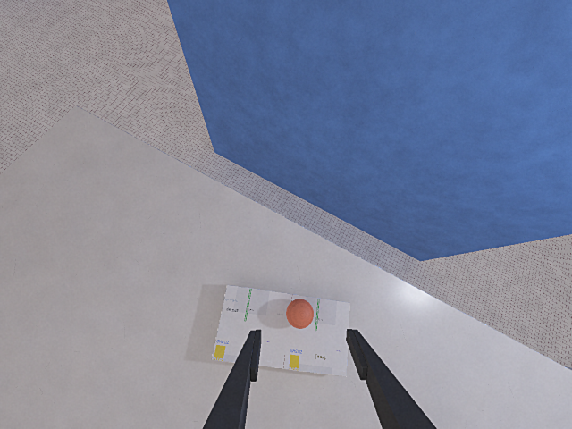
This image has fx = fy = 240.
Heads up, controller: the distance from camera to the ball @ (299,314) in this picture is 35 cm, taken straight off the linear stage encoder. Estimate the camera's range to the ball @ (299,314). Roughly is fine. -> 35 cm.
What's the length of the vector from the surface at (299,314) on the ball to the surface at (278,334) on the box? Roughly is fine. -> 6 cm.
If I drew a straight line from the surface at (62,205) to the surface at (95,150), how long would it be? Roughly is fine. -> 12 cm.
